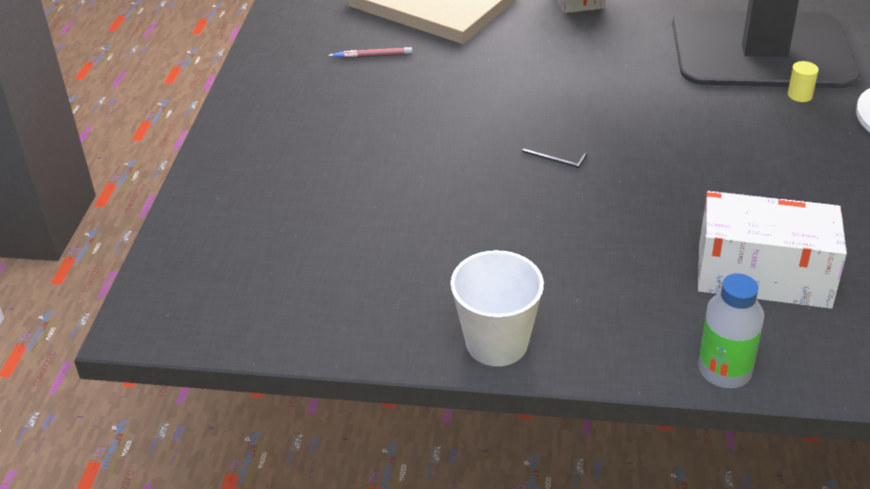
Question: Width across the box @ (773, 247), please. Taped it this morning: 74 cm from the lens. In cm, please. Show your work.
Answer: Depth ≈ 74.0 cm, as given
Edges: (700, 240), (845, 258)
Size in pixels = sqrt((845 - 700)^2 + (258 - 240)^2) = 146 px
Focal length ≈ 1090 px
Actual size = depth * size in pixels / focal length = 74.0 * 146 / 1090 = 9.9 cm
